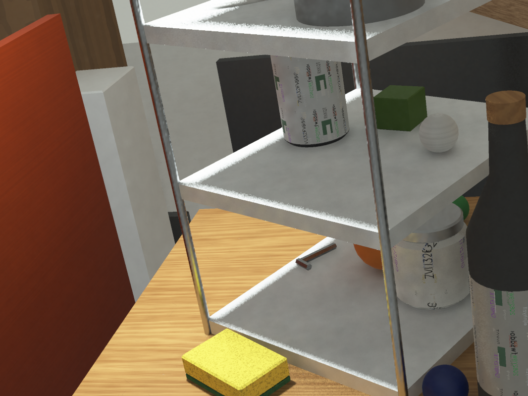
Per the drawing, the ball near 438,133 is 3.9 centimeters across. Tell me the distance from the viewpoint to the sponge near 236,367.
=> 89.1 centimeters
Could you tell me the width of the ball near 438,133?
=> 3.9 centimeters
